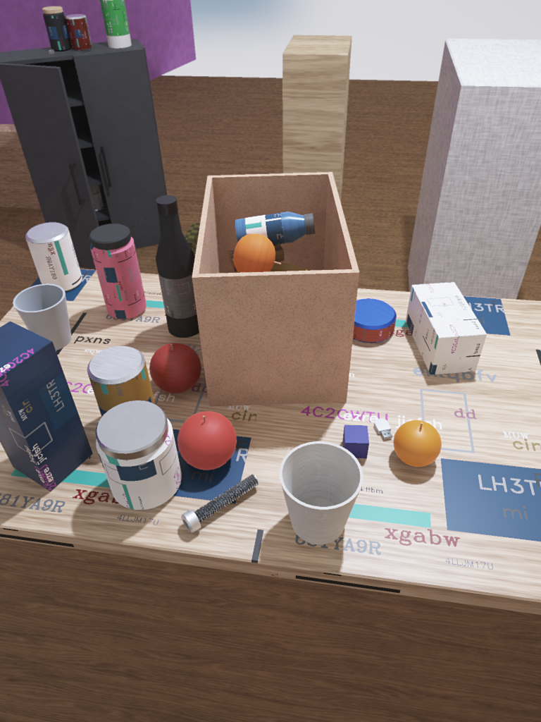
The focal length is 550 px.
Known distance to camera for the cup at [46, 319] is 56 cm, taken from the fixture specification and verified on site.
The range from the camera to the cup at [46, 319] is 56 cm.
